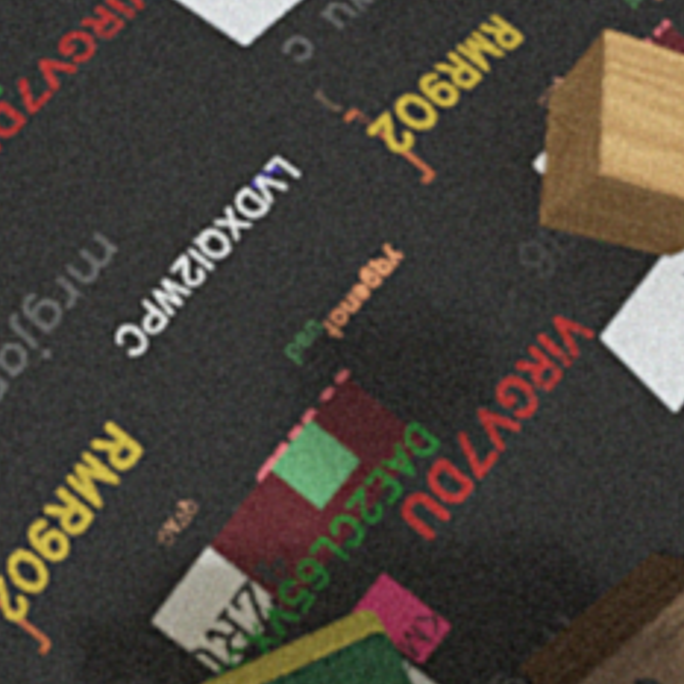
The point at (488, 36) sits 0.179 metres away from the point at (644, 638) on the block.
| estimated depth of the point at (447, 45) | 0.21 metres |
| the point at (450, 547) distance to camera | 0.186 metres |
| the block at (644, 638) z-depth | 0.155 metres |
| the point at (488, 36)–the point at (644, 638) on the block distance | 0.179 metres |
